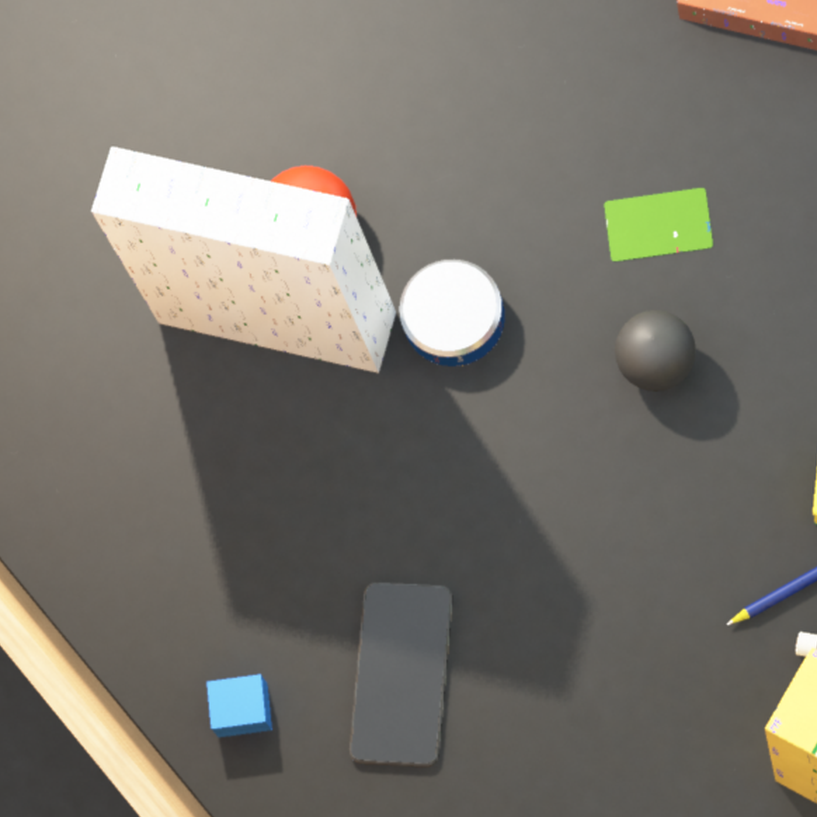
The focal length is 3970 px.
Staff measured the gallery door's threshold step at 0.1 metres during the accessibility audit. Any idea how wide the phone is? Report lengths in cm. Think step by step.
Distance from the camera ≈ 323.1 cm
Opposite edges: (357, 670), (445, 678)
Apparent size = √((445 - 357)² + (678 - 670)²) = 88 px
Actual size = distance from the camera × apparent size / focal length = 323.1 × 88 / 3970 = 7.2 cm
